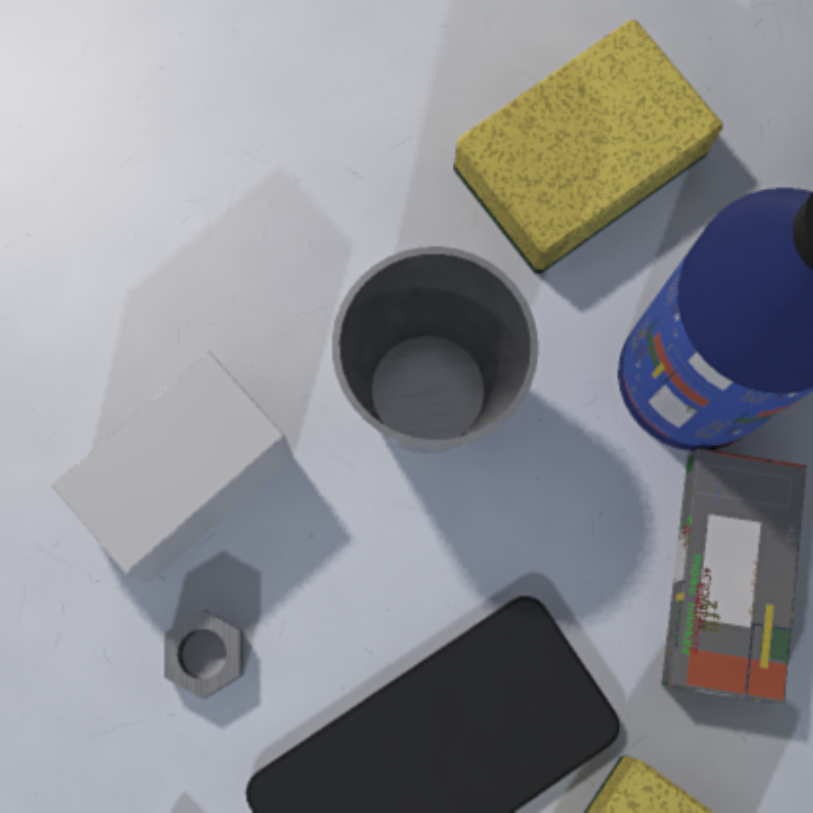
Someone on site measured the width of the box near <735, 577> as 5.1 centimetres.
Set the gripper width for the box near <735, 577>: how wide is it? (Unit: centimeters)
The answer is 5.1 centimetres.
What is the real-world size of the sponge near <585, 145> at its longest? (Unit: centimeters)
10.7 centimetres end to end.
